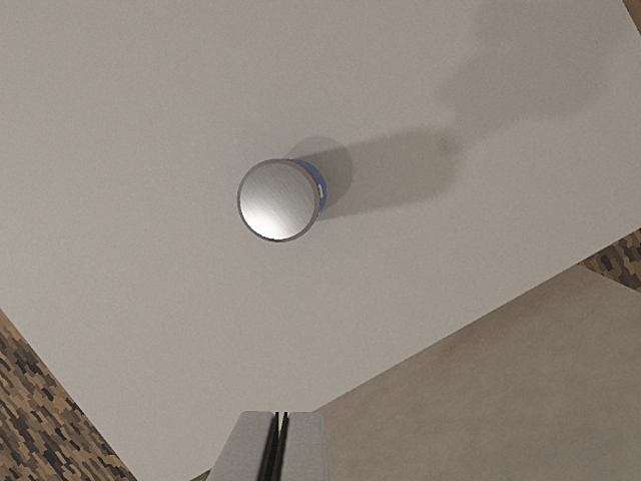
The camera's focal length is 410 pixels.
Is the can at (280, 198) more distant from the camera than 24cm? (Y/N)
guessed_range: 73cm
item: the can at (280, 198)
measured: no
Y
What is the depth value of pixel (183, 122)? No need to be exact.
46cm
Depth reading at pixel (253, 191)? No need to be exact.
36cm
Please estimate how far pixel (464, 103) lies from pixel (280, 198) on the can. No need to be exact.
23cm
